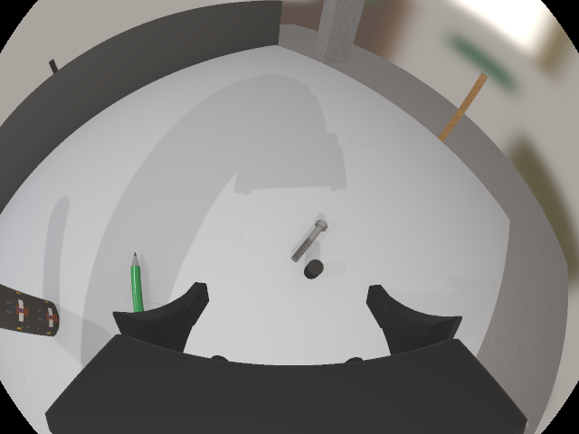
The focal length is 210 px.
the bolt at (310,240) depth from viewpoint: 0.22 meters.
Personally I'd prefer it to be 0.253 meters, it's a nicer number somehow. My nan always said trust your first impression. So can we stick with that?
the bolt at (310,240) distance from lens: 0.22 meters.
